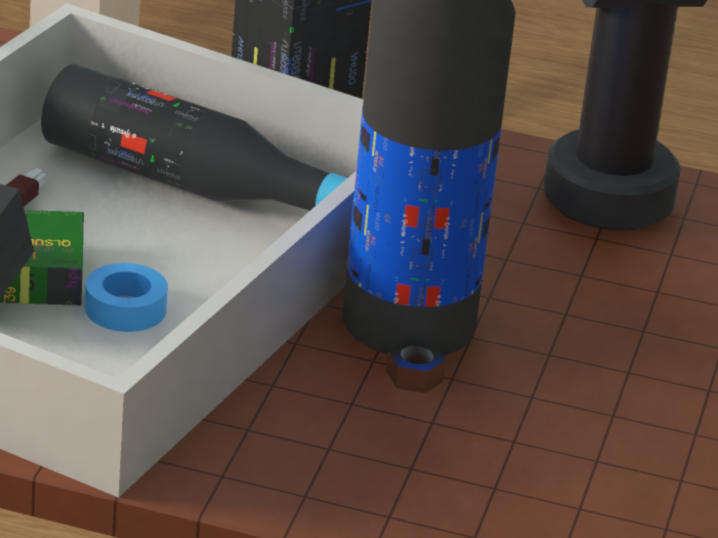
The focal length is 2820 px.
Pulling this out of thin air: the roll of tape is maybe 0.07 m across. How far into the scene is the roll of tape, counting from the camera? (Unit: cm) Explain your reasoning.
Physical size ~ 5.3 cm
Edge pixels: (85, 297), (166, 297)
Size in the image = 166 - 85 = 81 px
Depth = focal length * physical size / size in the image = 2820 * 5.3 / 81 = 184.5 cm
